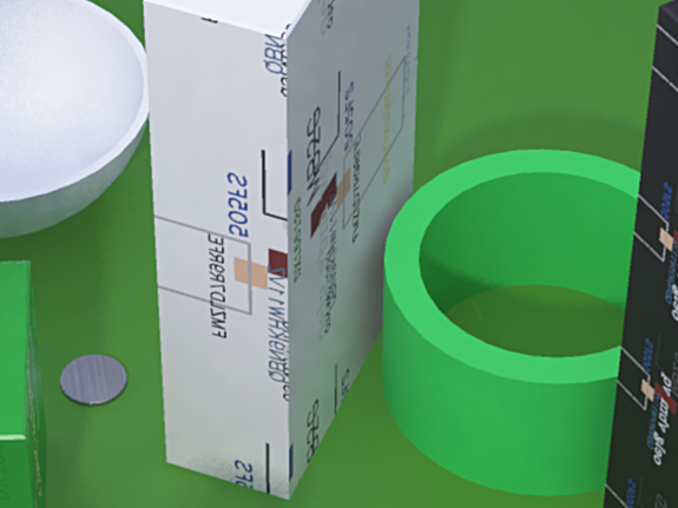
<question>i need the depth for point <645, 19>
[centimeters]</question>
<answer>That's 99.3 cm.</answer>
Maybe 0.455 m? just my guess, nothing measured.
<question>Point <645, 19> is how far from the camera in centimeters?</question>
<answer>99.3 cm or so.</answer>
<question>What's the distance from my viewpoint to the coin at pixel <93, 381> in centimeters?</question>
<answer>Estimated at 87 cm.</answer>
